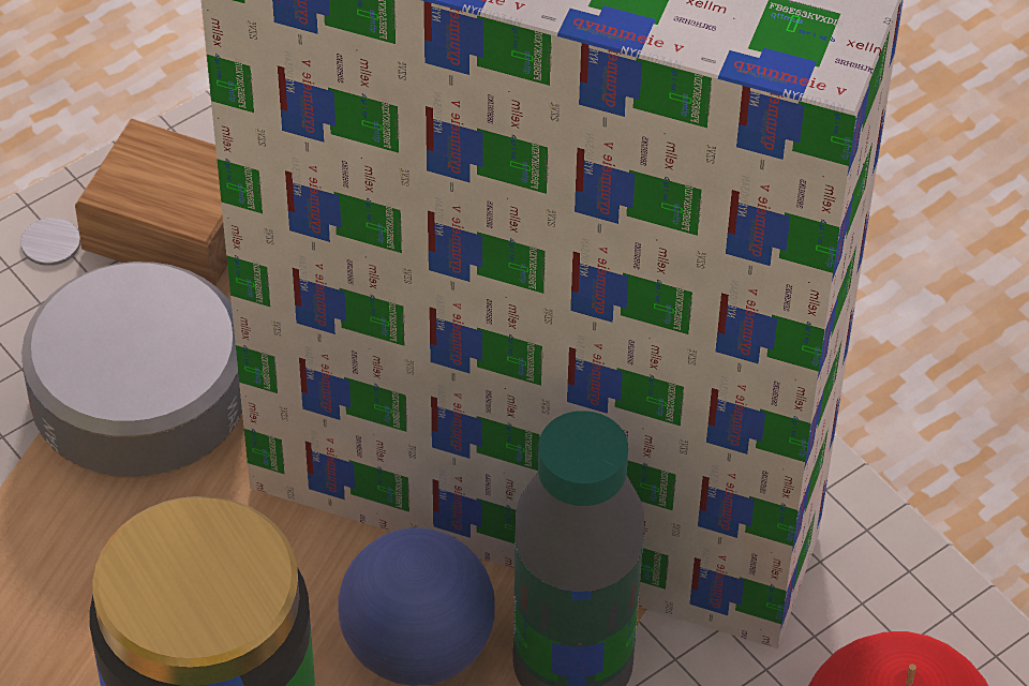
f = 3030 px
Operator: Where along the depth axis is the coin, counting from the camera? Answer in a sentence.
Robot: The z-distance from the camera to the coin is 49 inches.
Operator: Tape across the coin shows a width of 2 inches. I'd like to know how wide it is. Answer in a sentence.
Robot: The width across the coin works out to 2 inches.
